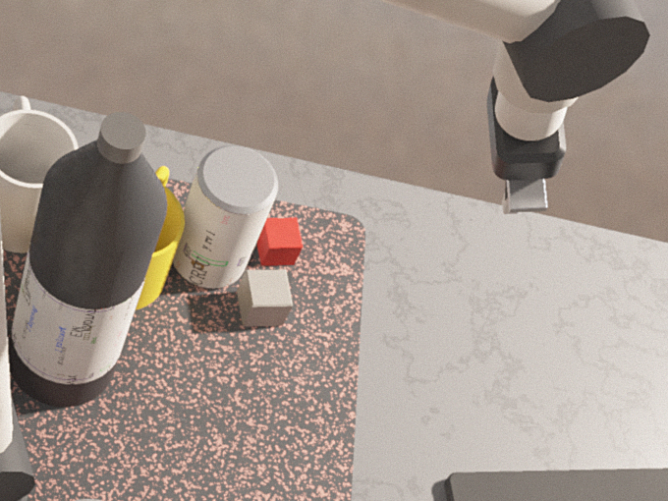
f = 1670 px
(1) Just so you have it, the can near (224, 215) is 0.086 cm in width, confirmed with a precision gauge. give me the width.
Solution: Roughly 6 cm. The 0.086 cm figure must have the wrong number or unit.
